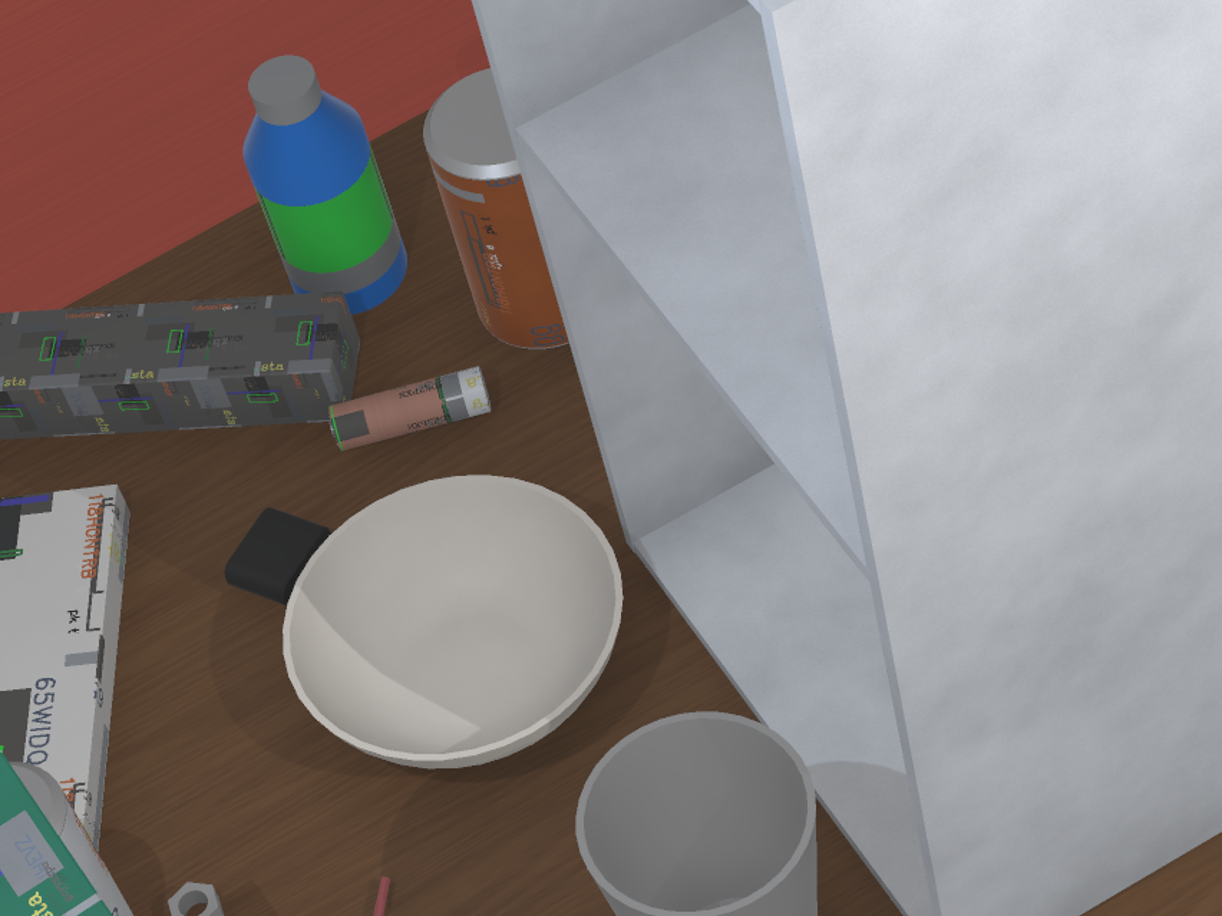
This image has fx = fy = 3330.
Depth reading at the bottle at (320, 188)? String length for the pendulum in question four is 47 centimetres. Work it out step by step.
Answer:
Real size ≈ 5.4 cm
Edges: (261, 204), (376, 164)
Apparent size = √((376 − 261)² + (204 − 164)²) = 122 px
Distance = focal length × real size / apparent size = 3330 × 5.4 / 122 = 147.4 cm
